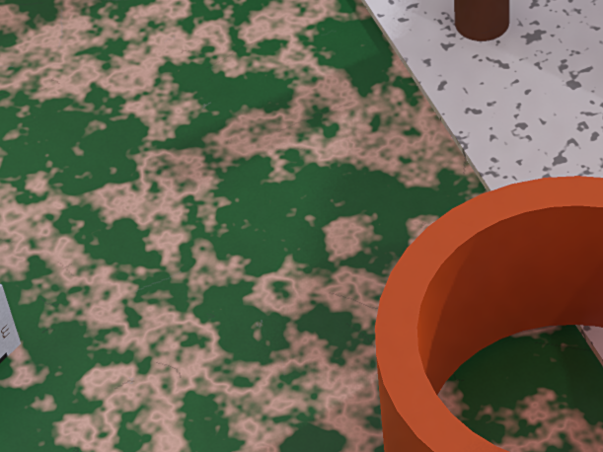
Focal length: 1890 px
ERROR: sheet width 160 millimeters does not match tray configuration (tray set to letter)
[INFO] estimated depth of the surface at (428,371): 471 millimeters
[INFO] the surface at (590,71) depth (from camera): 557 millimeters
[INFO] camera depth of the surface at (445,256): 454 millimeters
